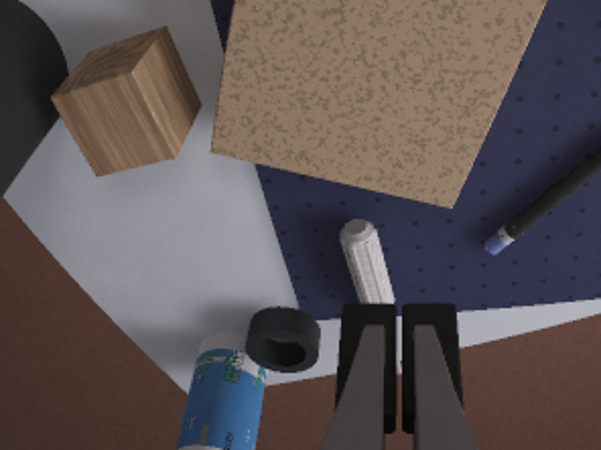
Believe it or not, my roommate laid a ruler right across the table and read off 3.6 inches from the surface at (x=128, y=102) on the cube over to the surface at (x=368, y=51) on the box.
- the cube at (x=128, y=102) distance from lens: 8.8 inches
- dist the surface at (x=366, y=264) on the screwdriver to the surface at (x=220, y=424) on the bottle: 4.9 inches
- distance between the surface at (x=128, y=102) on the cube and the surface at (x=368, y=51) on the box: 3.6 inches
